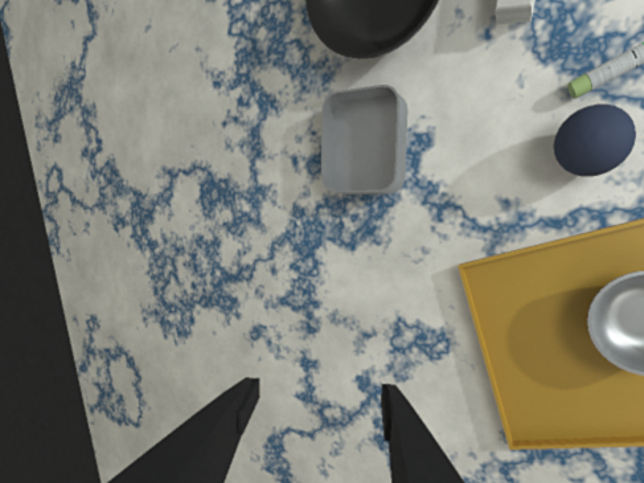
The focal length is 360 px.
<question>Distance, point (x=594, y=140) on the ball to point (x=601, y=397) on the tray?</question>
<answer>around 23.1 cm</answer>
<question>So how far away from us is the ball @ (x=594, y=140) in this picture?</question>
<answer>around 26.2 cm</answer>
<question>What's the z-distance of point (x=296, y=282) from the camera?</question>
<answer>around 47.1 cm</answer>
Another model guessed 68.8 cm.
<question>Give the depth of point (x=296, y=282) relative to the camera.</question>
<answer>around 47.1 cm</answer>
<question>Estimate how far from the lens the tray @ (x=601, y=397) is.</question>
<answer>around 30.6 cm</answer>
